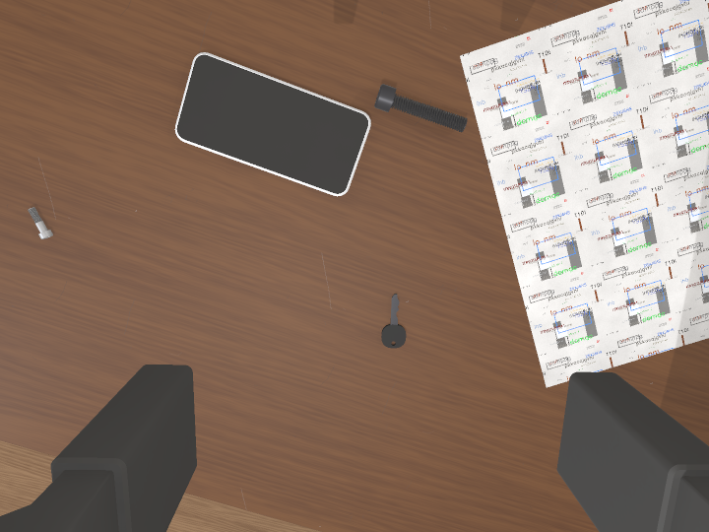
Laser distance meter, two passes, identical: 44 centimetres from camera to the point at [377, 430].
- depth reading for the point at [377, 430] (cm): 44
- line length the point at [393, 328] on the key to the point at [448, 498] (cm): 18.1
